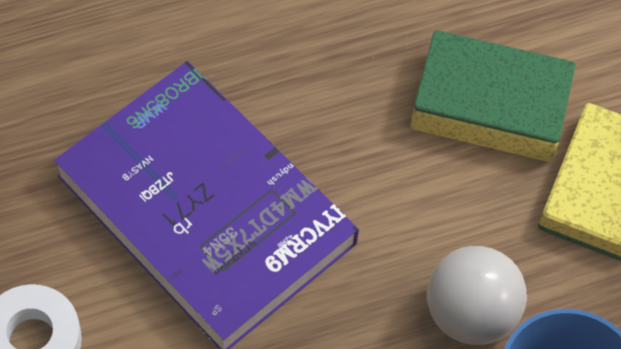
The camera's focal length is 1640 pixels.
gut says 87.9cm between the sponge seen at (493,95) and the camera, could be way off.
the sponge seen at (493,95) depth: 118.7cm
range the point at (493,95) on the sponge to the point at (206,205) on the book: 22.2cm
